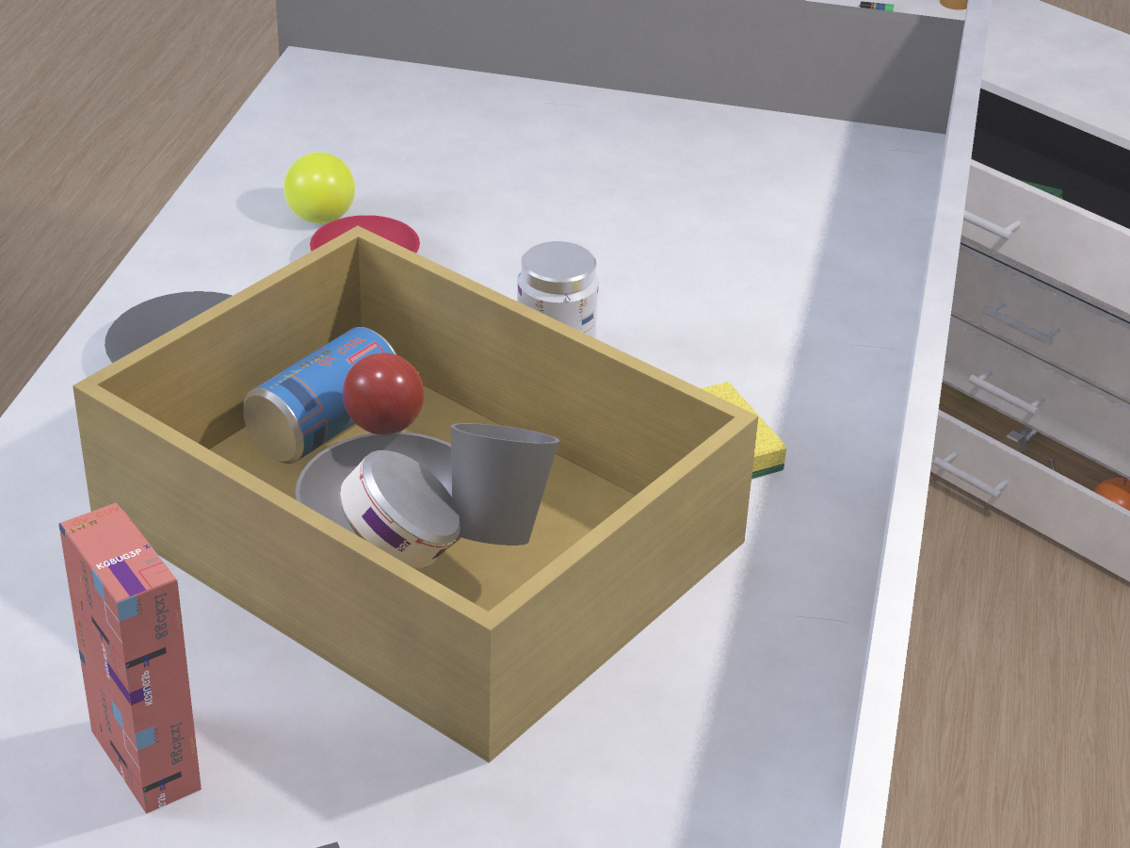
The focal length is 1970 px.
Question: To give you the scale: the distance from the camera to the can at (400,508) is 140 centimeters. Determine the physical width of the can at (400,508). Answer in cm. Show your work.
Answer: Depth ≈ 140.0 cm (as stated)
Edge pixels: (356, 468), (444, 550)
Size in pixels = sqrt((444 - 356)^2 + (550 - 468)^2) = 120 px
Actual size = depth * size in pixels / focal length = 140.0 * 120 / 1970 = 8.5 cm
